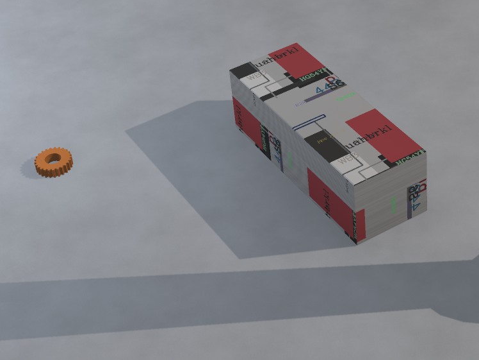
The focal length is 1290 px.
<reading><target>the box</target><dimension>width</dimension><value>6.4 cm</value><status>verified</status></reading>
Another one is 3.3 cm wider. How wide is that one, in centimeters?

9.7 cm

